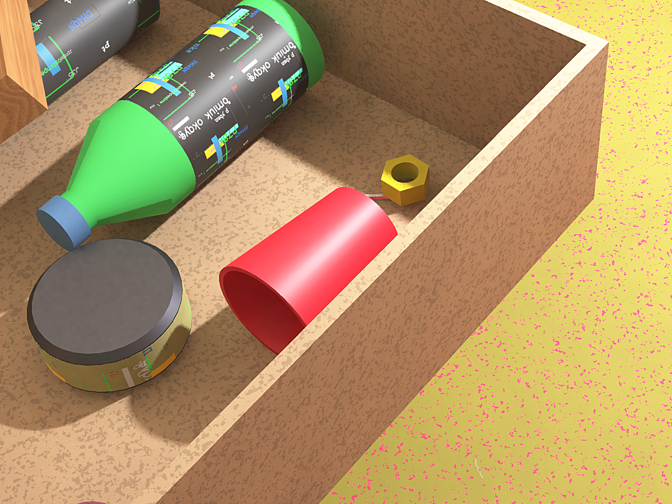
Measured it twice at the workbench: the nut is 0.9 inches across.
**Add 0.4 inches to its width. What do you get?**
That would be 1.3 inches.

